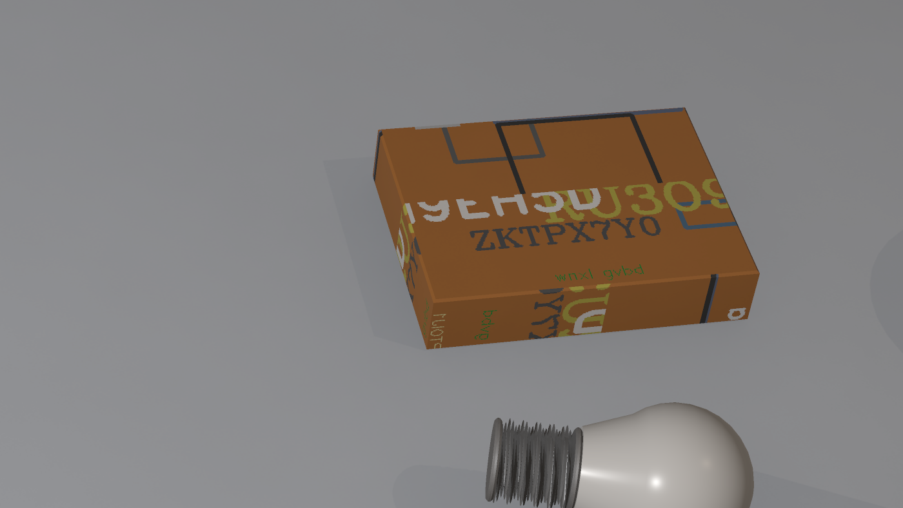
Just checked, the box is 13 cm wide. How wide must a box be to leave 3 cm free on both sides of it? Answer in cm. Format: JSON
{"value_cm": 19}

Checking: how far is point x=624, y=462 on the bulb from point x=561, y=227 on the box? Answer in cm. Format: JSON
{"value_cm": 13.5}

